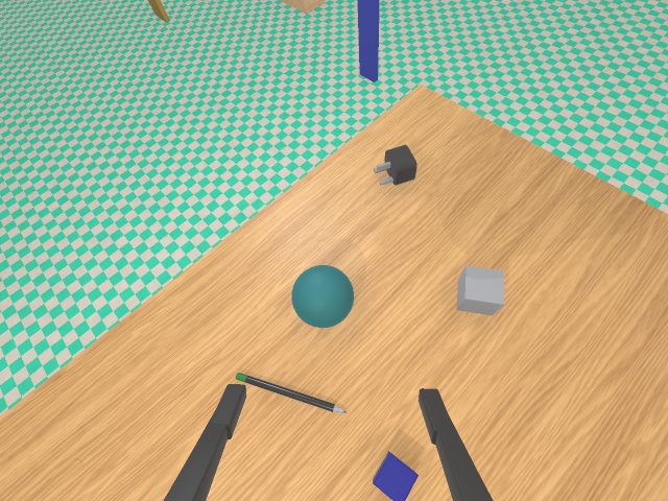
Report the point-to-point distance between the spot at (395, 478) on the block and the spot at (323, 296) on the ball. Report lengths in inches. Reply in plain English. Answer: About 6.5 inches.
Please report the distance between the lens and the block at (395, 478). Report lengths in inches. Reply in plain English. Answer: Around 11.2 inches.
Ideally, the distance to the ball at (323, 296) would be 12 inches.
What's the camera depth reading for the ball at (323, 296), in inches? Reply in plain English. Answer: I'd say 12.9 inches.
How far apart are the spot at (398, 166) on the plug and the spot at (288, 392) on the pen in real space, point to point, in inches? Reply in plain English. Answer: The distance is about 11.6 inches.
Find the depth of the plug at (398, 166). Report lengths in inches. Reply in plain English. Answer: Approximately 17 inches.
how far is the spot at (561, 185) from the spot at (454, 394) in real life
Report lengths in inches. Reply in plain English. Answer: I'd say 11.9 inches.
